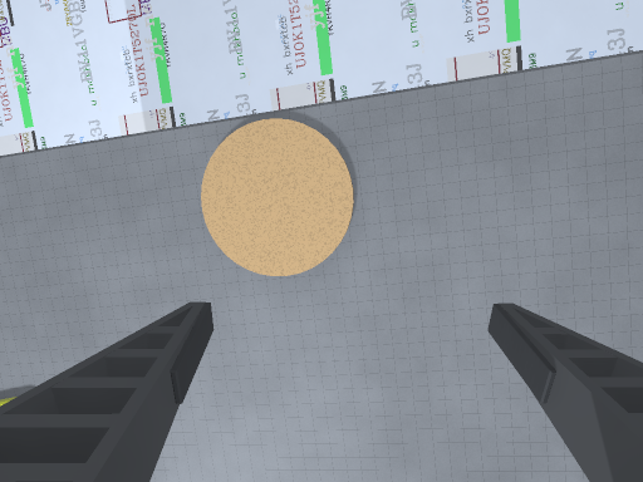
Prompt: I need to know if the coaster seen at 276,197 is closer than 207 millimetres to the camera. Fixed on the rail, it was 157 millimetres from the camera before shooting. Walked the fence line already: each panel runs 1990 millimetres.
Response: Yes

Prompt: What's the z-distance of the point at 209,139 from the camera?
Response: It's 162 millimetres away.

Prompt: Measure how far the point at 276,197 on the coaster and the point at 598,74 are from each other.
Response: It comes to 129 millimetres.

